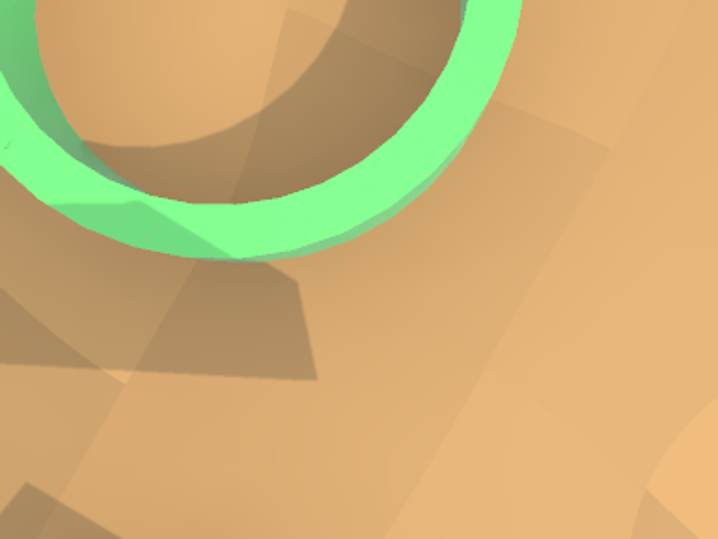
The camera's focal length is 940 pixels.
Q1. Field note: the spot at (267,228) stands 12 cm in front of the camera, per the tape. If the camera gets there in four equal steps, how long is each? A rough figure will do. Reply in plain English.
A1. That would be 3 cm.

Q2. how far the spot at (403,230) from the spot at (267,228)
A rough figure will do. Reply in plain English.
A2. I get 3 cm.

